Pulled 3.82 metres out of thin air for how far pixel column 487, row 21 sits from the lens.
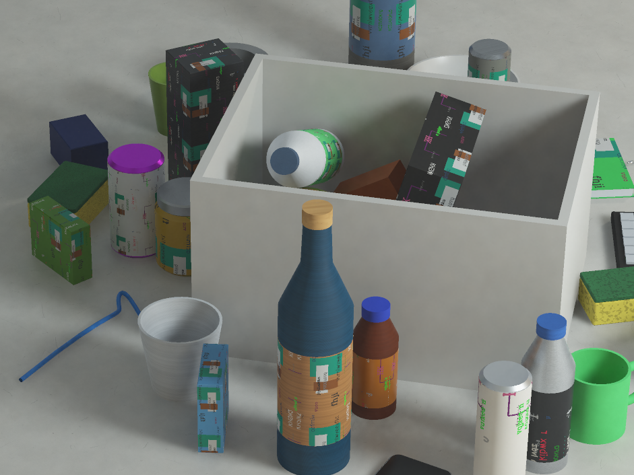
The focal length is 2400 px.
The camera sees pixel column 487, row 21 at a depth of 3.36 metres.
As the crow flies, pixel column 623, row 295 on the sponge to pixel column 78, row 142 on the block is 0.71 metres.
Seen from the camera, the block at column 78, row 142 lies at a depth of 2.95 metres.
